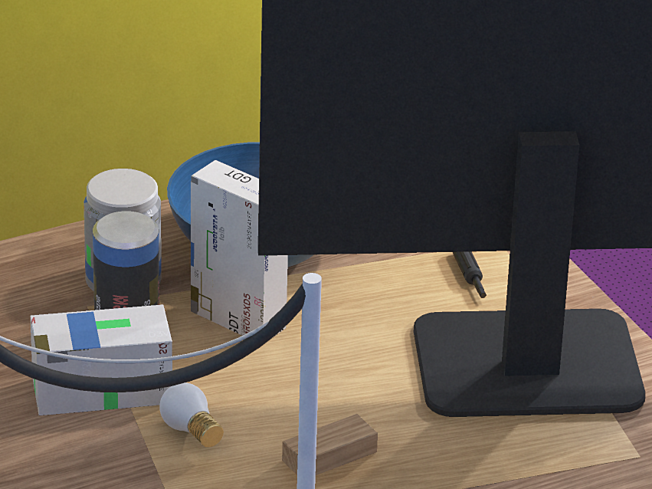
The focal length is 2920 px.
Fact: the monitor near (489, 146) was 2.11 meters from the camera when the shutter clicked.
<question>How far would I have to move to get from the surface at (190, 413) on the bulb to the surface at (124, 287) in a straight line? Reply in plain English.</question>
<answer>It comes to 0.13 meters.</answer>
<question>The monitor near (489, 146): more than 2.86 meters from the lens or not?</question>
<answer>no</answer>
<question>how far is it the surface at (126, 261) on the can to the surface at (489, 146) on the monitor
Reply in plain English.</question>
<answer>Straight line: 0.29 meters.</answer>
